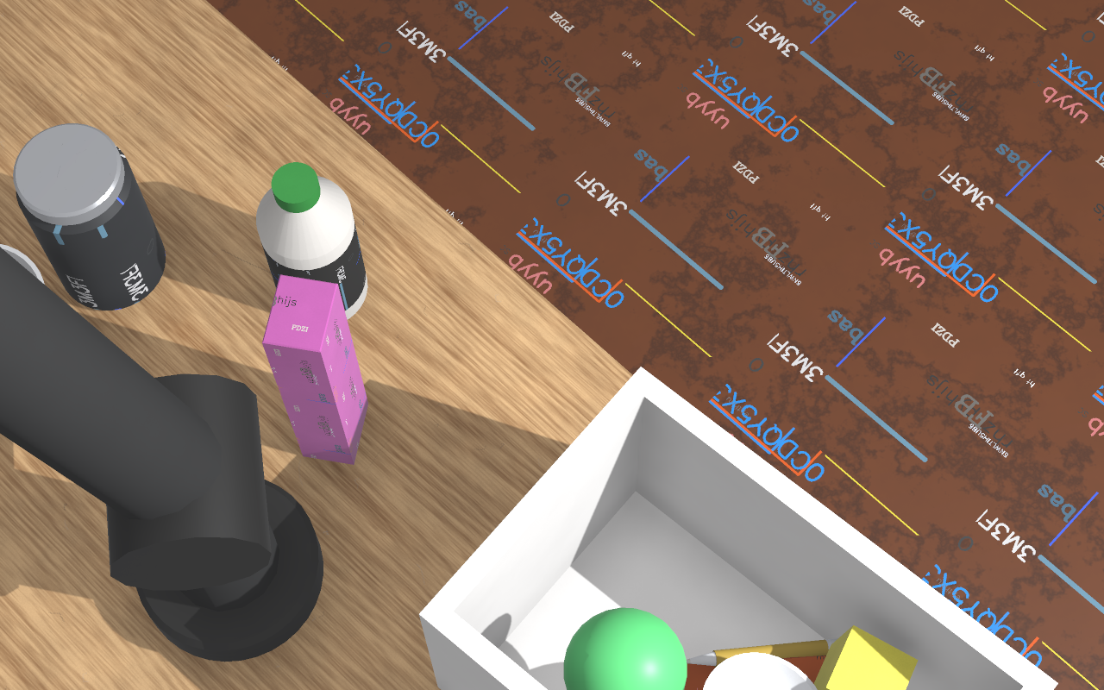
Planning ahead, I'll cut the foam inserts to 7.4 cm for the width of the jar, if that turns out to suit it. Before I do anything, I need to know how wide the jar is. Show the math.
Depth ≈ 126.1 cm
Opposite edges: (39, 242), (140, 191)
Span in the image = √((140 - 39)² + (242 - 191)²) = 113 px
Focal length ≈ 1910 px
Physical span = depth · span in the image / focal length = 126.1 · 113 / 1910 = 7.5 cm
